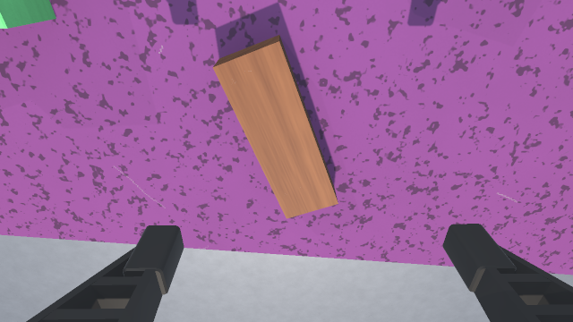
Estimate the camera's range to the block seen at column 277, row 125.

13.7 centimeters

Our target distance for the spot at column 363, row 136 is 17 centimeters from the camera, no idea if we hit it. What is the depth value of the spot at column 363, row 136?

15.6 centimeters

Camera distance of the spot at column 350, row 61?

13.7 centimeters

